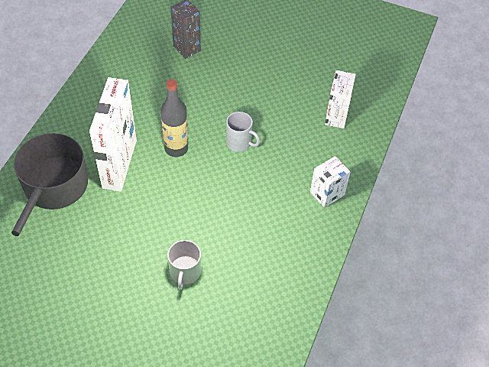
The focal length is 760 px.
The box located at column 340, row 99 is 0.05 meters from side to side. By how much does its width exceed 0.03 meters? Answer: 0.02 meters
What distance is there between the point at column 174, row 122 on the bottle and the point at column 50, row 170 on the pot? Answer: Roughly 0.36 meters
